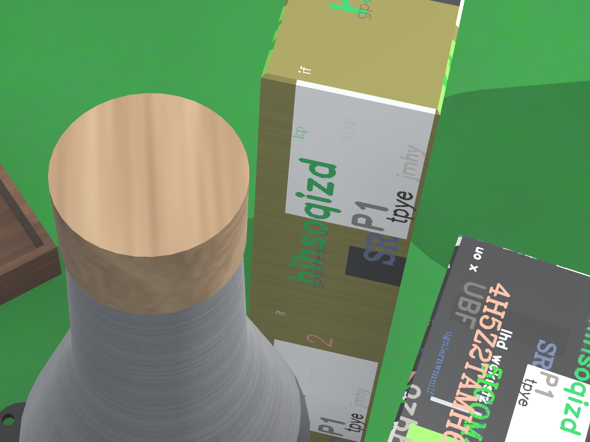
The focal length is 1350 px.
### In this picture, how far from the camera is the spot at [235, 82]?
50.8cm.

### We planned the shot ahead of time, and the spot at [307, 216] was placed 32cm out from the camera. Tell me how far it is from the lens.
32cm.

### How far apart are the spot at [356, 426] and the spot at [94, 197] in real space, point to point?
22.5cm.

